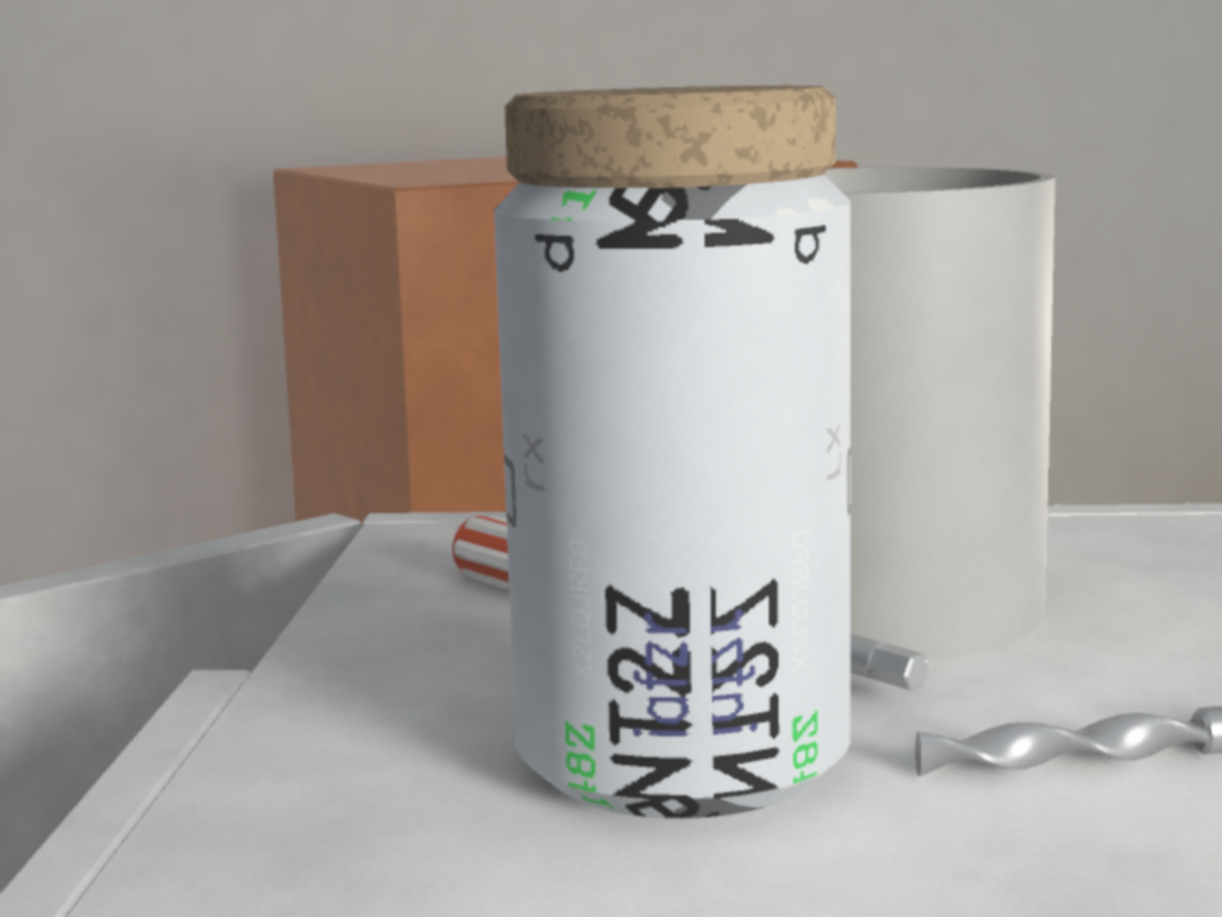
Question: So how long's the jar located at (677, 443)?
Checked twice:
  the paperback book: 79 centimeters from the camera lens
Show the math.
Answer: Distance from the camera ≈ 31.6 cm
Opposite edges: (668, 87), (688, 819)
Apparent span = sqrt((688 - 668)^2 + (819 - 87)^2) = 732 px
Focal length ≈ 1870 px
Actual span = distance from the camera * apparent span / focal length = 31.6 * 732 / 1870 = 12.4 cm
